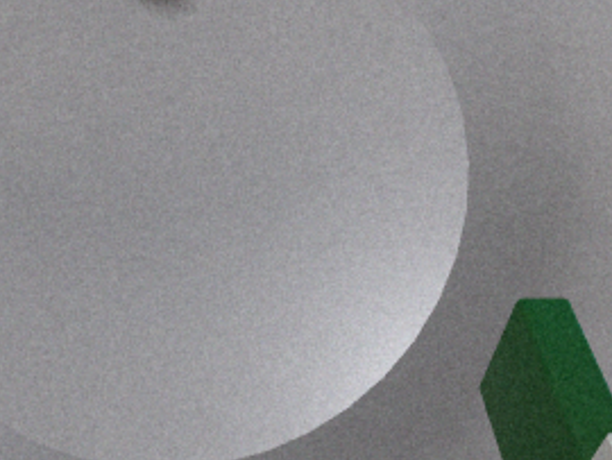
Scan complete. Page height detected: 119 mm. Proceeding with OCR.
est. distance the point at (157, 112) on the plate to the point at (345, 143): 40 mm
